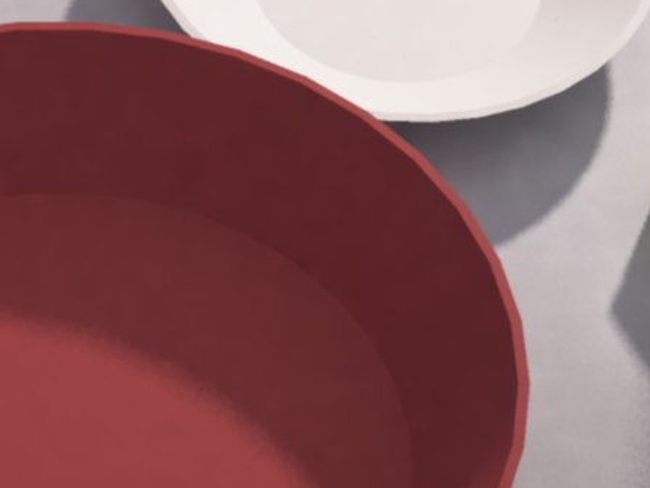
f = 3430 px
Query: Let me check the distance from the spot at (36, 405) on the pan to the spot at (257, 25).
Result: As the crow flies, the spot at (36, 405) on the pan to the spot at (257, 25) is 153 millimeters.
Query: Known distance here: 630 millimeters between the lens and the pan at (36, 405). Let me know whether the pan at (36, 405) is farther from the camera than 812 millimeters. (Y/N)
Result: N
